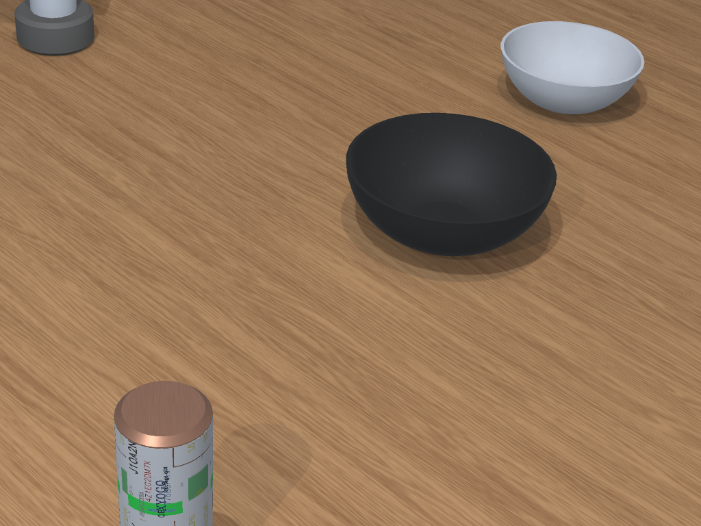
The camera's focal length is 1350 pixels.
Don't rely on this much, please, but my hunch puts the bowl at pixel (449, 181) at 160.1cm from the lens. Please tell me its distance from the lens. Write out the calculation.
True span ≈ 16.6 cm
Edges: (350, 184), (555, 184)
Span in pixels = 555 − 350 = 205 px
Distance = focal length × true span / span in pixels = 1350 × 16.6 / 205 = 109.3 cm
